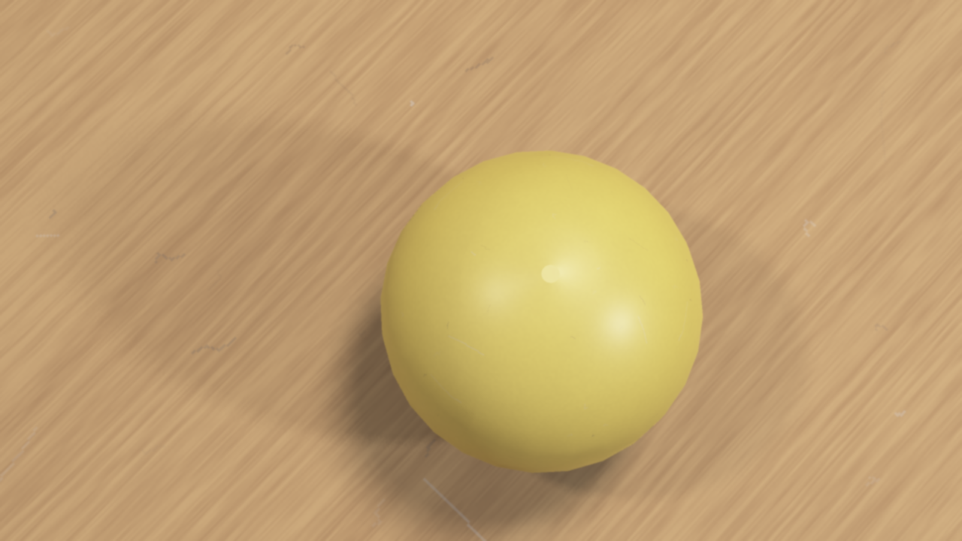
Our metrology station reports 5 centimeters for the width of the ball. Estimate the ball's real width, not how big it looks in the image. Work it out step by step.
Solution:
Physical span: about 5.0 cm (from the question)
So the width is 5.0 cm.
